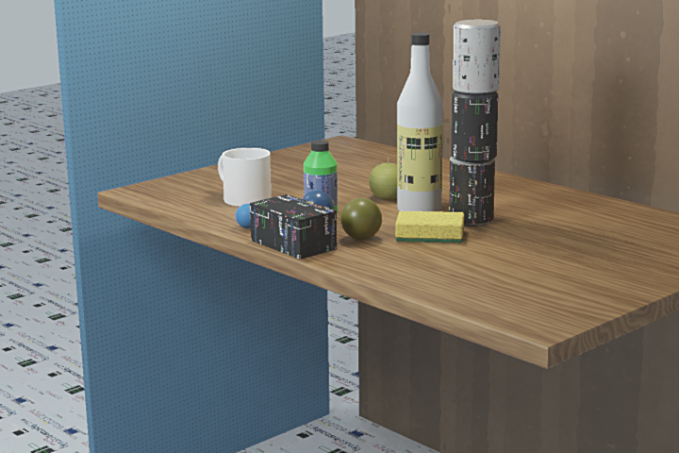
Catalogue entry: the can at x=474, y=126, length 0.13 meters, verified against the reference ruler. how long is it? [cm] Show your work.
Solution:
Physical size = 13.0 cm (given)
So the length is 13.0 cm.
